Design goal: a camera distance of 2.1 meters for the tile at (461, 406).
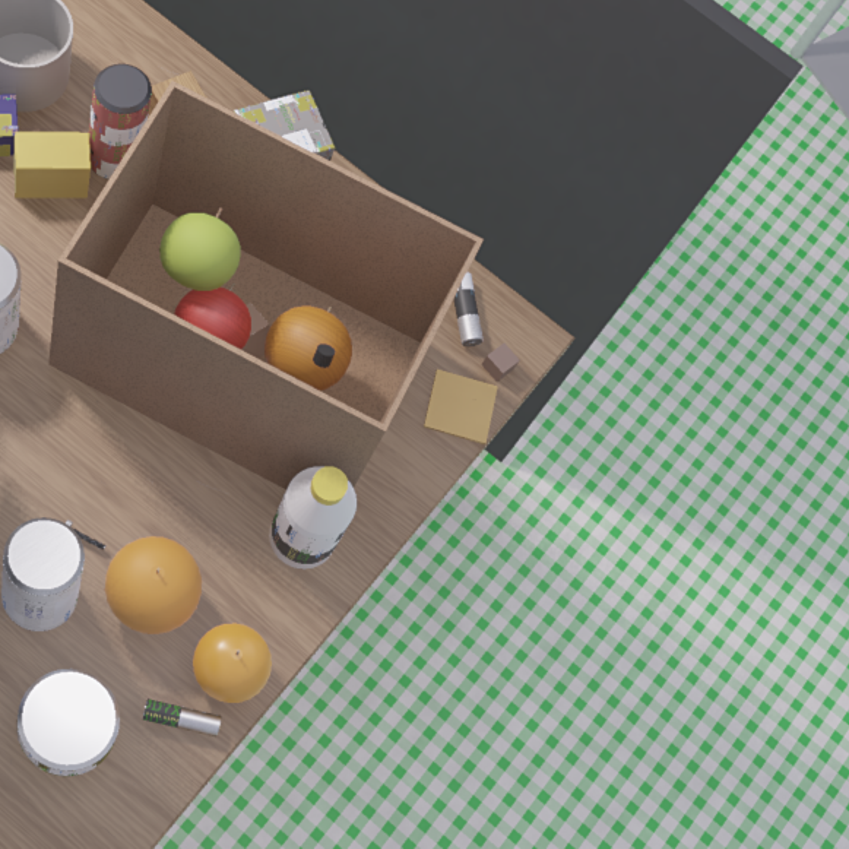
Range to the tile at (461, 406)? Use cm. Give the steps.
Actual span: about 5.9 cm
Endpoints: (430, 399), (491, 414)
Span in pixels = sqrt((491 - 430)^2 + (414 - 399)^2) = 63 px
Focal length: about 1840 px
Distance = focal length * actual span / span in pixels = 1840 * 5.9 / 63 = 172.3 cm
